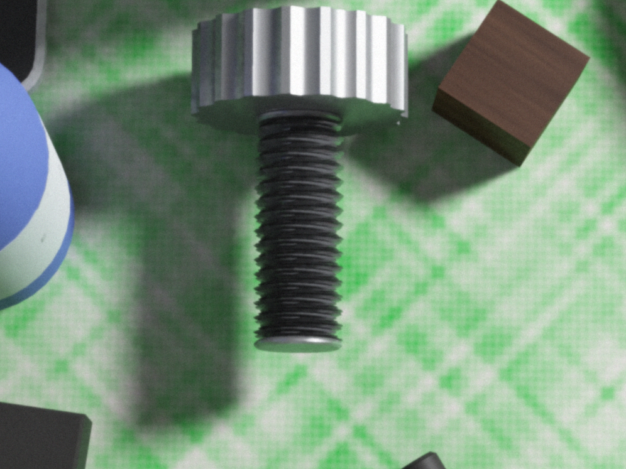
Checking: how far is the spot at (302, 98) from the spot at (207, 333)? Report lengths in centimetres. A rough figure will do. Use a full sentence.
A straight line from the spot at (302, 98) to the spot at (207, 333) would be 7 cm long.

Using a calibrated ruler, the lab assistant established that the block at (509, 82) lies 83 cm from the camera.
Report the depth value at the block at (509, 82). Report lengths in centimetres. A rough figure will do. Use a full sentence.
The block at (509, 82) is at a depth of 83 cm.

